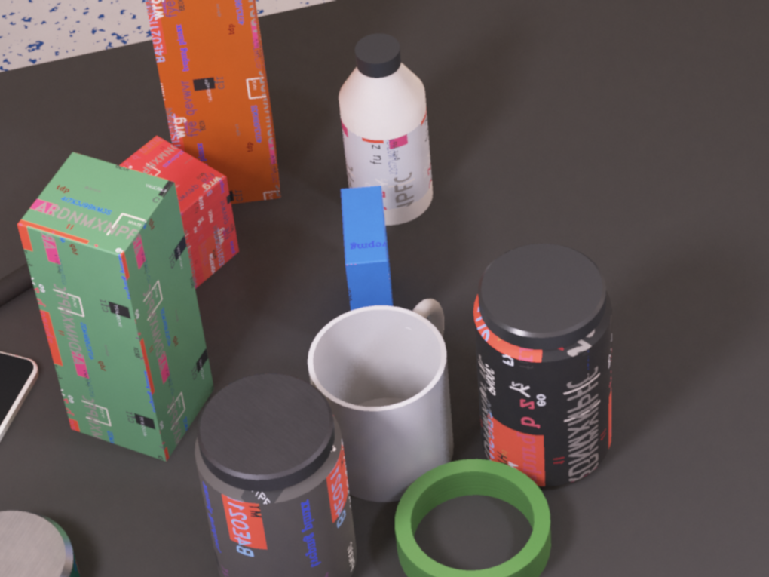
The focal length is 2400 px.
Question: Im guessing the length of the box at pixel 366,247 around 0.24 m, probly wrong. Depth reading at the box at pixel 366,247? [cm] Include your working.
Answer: Real size ≈ 8.0 cm
Endpoints: (359, 187), (371, 305)
Size in the image = √((371 - 359)² + (305 - 187)²) = 119 px
Depth = focal length × real size / size in the image = 2400 × 8.0 / 119 = 161.3 cm
